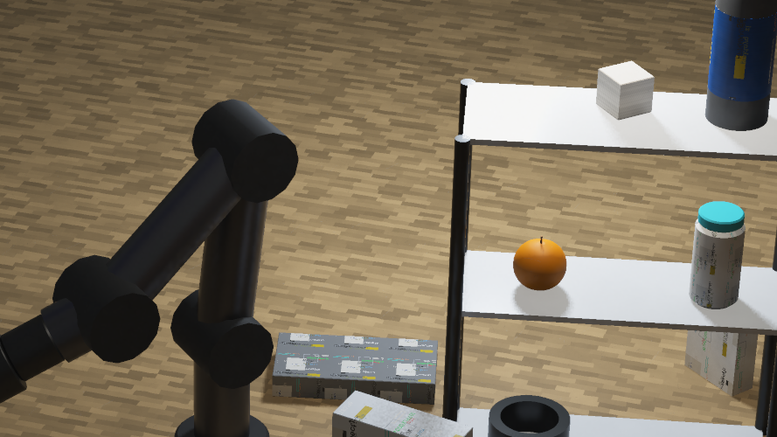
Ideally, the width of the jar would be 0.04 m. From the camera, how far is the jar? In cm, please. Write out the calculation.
Physical size: about 6.0 cm
Edges: (692, 252), (741, 257)
Size in the image = sqrt((741 - 692)^2 + (257 - 252)^2) = 49 px
Focal length: about 2850 px
Distance = focal length * physical size / size in the image = 2850 * 6.0 / 49 = 349.0 cm
